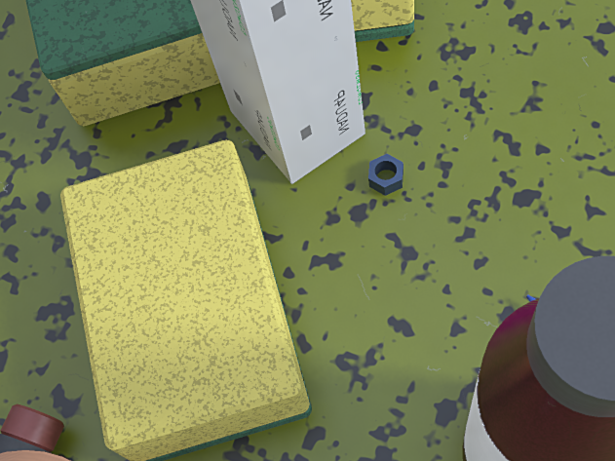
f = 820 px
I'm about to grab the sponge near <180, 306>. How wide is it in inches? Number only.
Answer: 2.6
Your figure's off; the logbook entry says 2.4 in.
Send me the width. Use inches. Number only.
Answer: 2.4
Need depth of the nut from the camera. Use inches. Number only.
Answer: 11.7
